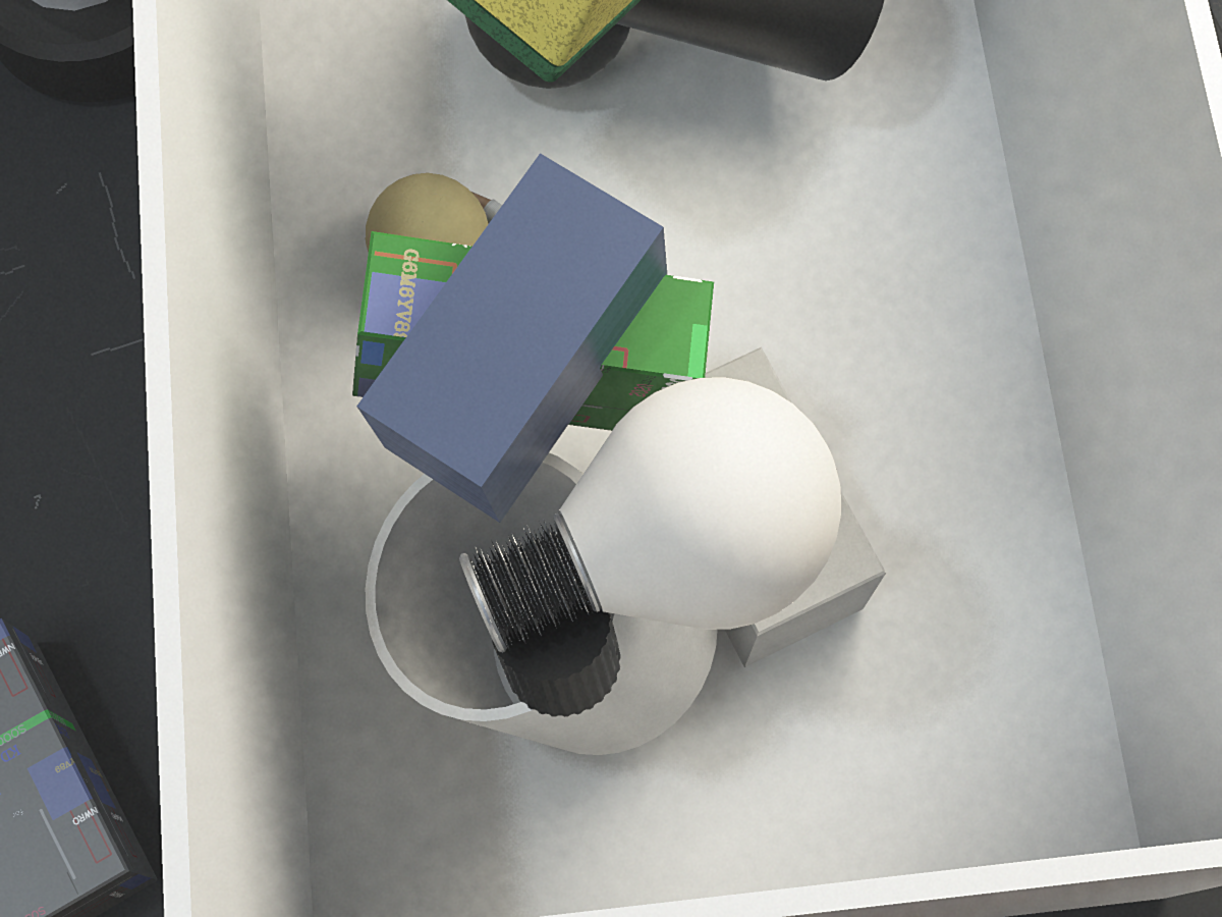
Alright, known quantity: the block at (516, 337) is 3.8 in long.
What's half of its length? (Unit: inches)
1.9 in

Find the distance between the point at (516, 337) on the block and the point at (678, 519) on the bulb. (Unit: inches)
2.9 in

